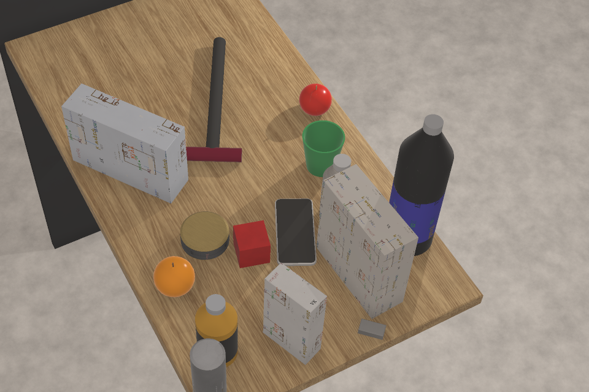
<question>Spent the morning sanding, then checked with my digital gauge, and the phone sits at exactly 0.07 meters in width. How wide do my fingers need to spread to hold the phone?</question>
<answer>0.07 meters.</answer>
